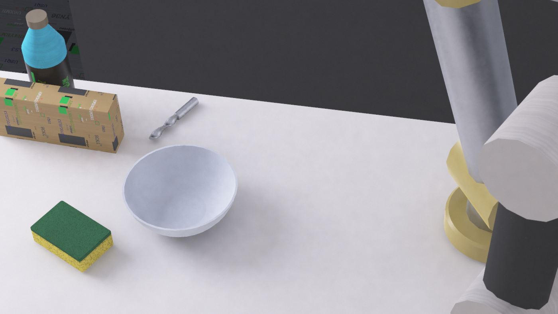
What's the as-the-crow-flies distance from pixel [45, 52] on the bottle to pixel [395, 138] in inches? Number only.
20.8
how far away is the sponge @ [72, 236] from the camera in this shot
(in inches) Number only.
60.5
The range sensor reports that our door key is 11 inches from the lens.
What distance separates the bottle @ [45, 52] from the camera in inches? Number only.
64.5
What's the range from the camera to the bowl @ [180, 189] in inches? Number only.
63.9
